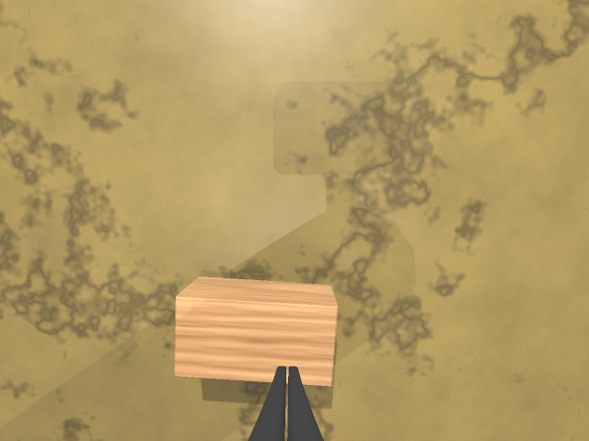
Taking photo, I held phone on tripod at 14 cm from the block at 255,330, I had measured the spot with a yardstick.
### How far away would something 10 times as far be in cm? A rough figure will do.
140 cm

